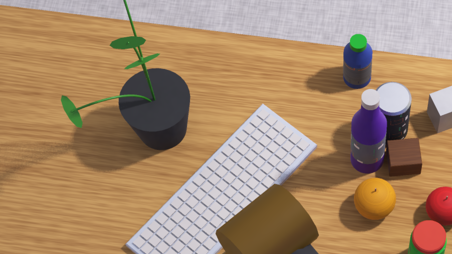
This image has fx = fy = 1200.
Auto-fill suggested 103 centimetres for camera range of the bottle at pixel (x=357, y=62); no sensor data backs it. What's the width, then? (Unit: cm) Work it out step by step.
Distance from the camera ≈ 213.2 cm
Edge pixels: (343, 61), (371, 61)
Size in pixels = 371 − 343 = 28 px
Physical size = distance from the camera × size in pixels ÷ focal length = 213.2 × 28 ÷ 1200 = 5.0 cm
